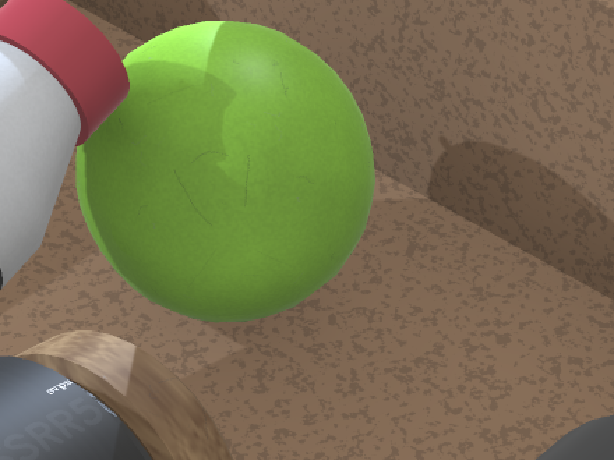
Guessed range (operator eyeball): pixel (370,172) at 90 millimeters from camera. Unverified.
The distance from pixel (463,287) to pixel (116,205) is 86 millimeters.
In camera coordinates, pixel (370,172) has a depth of 428 millimeters.
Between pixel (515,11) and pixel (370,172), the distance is 46 millimeters.
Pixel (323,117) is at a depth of 414 millimeters.
